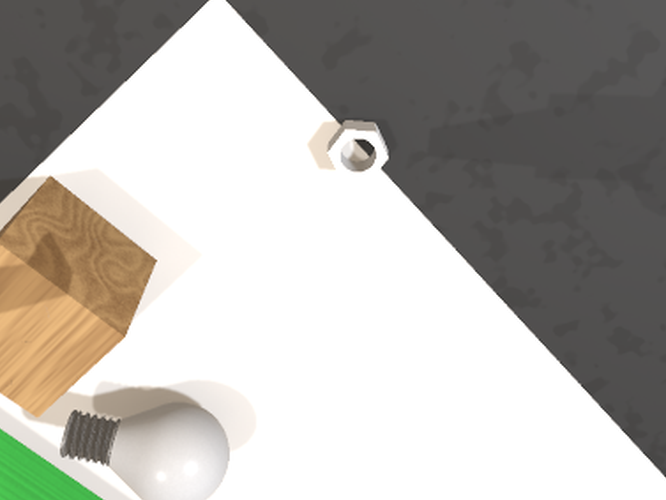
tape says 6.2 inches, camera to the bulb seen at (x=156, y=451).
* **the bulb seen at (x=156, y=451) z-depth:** 6.2 inches
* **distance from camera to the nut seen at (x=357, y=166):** 5.7 inches
